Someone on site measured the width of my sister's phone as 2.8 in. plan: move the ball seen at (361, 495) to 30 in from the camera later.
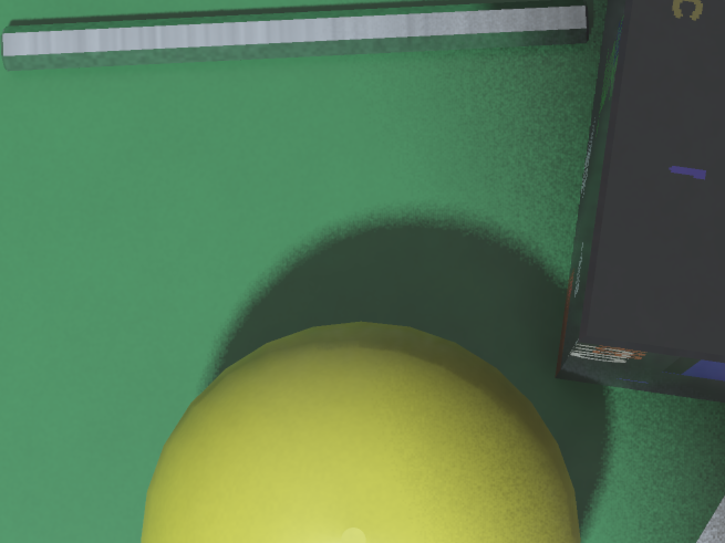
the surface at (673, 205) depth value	11.5 in
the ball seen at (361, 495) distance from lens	11.8 in
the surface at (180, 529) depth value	12.2 in
